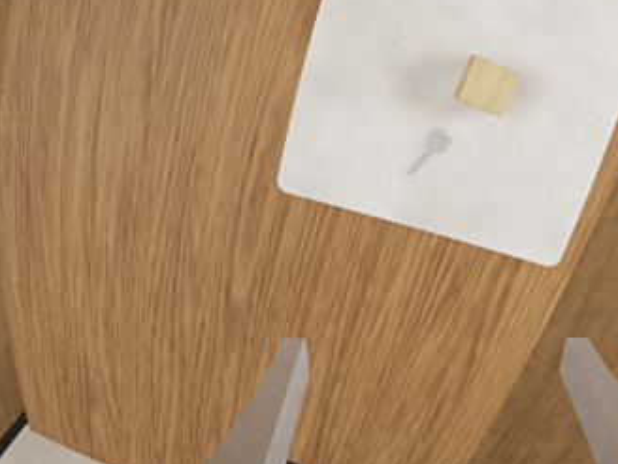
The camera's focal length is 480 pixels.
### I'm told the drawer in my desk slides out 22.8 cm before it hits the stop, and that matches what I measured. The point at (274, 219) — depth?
The camera is 44.1 cm from the point at (274, 219).

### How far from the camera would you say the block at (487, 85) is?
32.7 cm.

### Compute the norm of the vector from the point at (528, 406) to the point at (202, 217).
Around 122.6 cm, point to point.

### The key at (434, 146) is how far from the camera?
38.4 cm, roughly.

